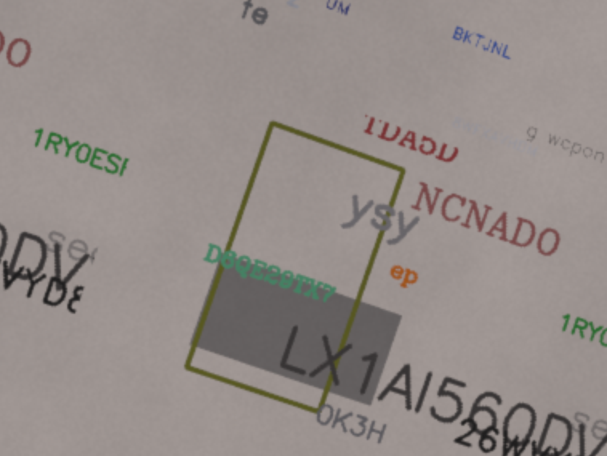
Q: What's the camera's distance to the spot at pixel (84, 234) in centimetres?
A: 17.1 centimeters
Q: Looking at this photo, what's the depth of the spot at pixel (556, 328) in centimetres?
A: 16.9 centimeters
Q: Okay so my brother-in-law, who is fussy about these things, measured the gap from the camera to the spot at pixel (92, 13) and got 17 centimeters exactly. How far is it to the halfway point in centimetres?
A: 8.5 centimeters
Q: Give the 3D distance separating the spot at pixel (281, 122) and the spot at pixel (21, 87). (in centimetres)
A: 4.5 centimeters
